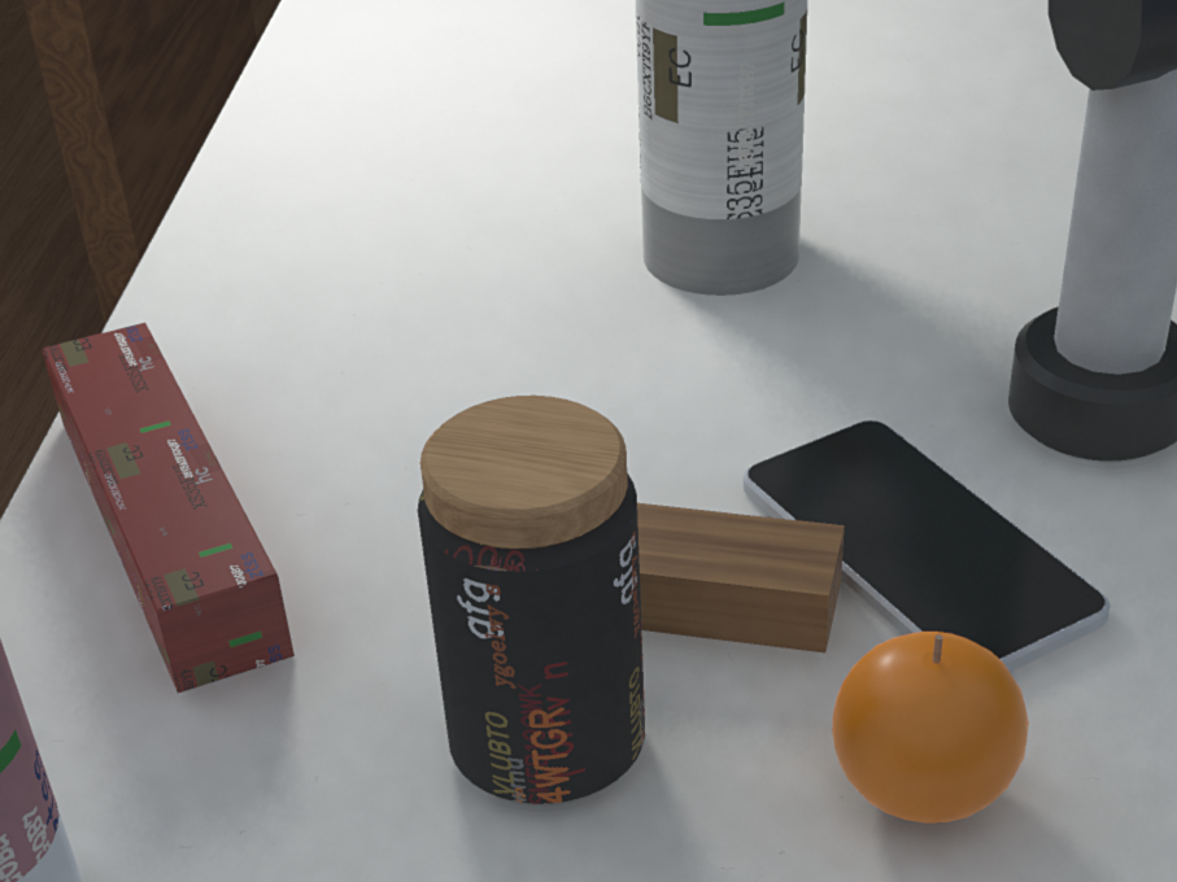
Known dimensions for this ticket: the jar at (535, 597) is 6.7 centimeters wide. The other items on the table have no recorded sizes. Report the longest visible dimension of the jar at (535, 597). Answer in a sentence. The longest visible dimension of the jar at (535, 597) is 13.7 centimeters.
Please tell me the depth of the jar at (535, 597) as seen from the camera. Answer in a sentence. The jar at (535, 597) has a depth from the camera of 57 centimeters.
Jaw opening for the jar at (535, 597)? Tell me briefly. Edge to edge, the jar at (535, 597) spans 6.7 centimeters.
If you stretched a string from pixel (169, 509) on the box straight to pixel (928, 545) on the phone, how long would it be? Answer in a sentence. A straight line from pixel (169, 509) on the box to pixel (928, 545) on the phone would be 29 centimeters long.
